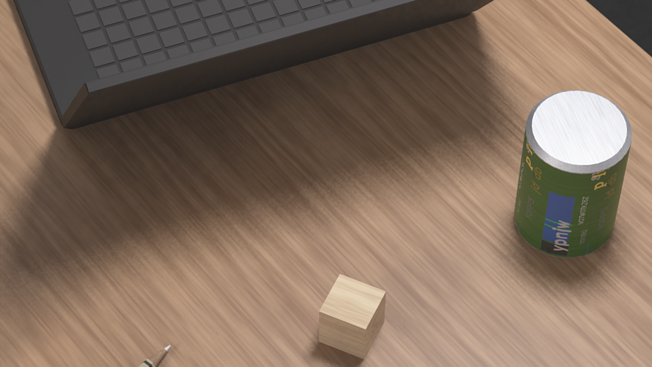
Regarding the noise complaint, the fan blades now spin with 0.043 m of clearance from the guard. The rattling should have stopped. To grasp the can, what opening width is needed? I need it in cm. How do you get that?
Distance from the camera ≈ 142.0 cm
Edges: (520, 167), (622, 181)
Size in the image = √((622 - 520)² + (181 - 167)²) = 103 px
Focal length ≈ 2020 px
Actual size = distance from the camera × size in the image / focal length = 142.0 × 103 / 2020 = 7.2 cm
